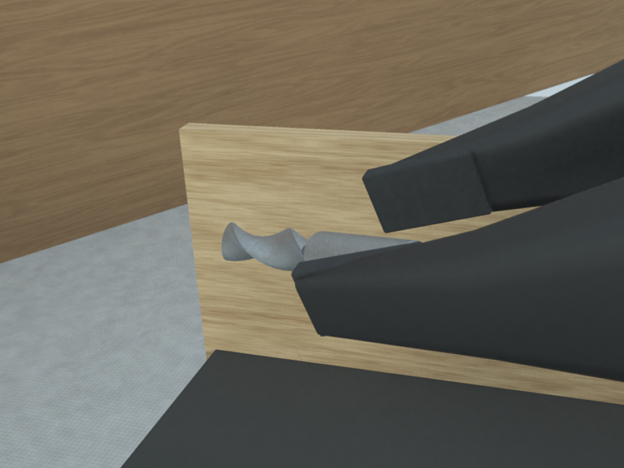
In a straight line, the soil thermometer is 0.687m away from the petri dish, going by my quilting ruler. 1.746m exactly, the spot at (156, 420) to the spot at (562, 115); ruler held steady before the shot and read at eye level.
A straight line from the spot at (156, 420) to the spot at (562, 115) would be 1.746m long.
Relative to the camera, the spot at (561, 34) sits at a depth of 4.196m.
